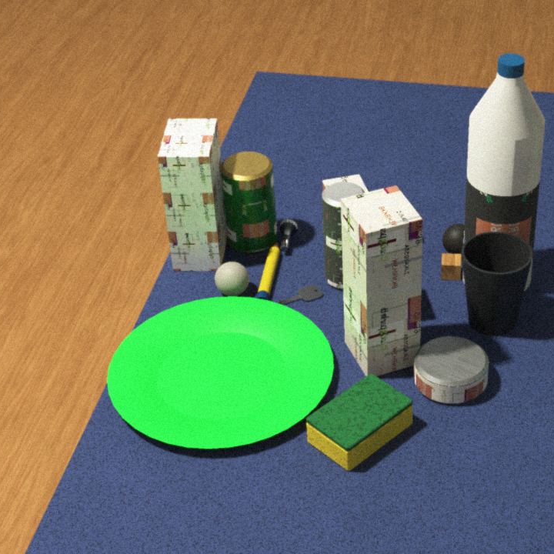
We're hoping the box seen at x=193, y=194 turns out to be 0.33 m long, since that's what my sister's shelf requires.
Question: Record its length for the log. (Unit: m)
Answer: Approx. 0.19 m

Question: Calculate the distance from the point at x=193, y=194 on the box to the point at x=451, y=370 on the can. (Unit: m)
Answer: Approx. 0.39 m

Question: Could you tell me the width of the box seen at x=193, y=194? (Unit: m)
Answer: Approx. 0.08 m

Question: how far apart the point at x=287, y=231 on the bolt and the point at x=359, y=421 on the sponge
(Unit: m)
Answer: Approx. 0.39 m

